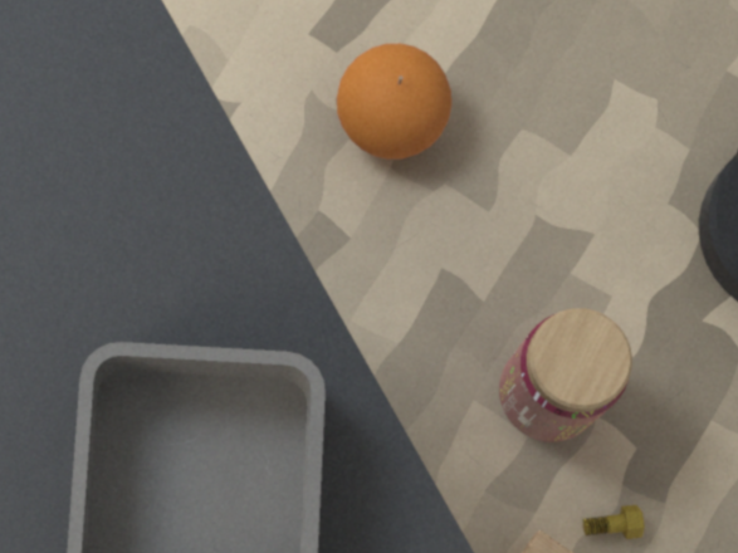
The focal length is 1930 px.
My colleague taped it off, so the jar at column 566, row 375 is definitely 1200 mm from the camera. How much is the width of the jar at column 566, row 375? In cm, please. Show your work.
Depth ≈ 120.0 cm (given)
Opposite edges: (527, 337), (602, 412)
Span in pixels = √((602 − 527)² + (412 − 337)²) = 106 px
Real span = depth × span in pixels / focal length = 120.0 × 106 / 1930 = 6.6 cm
